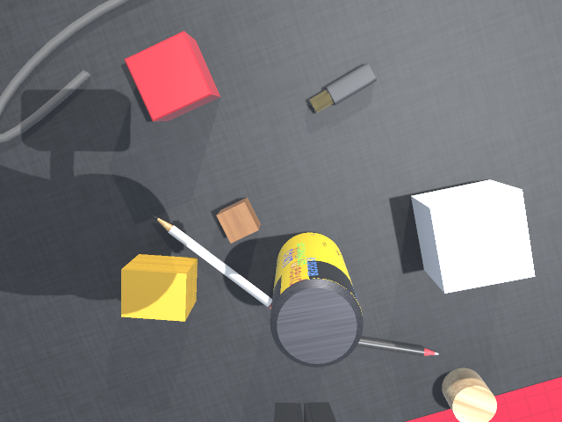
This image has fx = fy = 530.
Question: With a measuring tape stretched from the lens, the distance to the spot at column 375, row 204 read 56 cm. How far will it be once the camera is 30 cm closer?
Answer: 26 cm.

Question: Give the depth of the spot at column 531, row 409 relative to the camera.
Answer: 146.9 cm.

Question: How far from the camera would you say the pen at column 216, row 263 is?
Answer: 56.5 cm.

